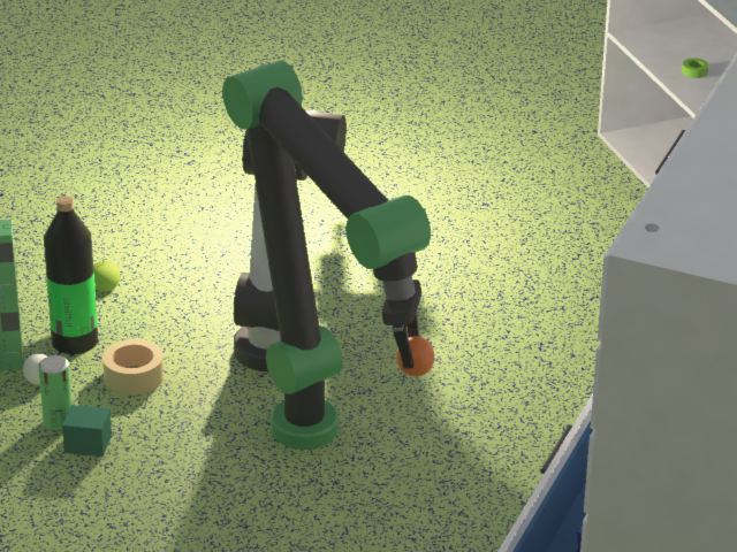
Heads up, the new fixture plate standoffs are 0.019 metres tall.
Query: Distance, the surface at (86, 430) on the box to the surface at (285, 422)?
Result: Roughly 0.35 metres
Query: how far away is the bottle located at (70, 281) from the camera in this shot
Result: Roughly 4.2 metres
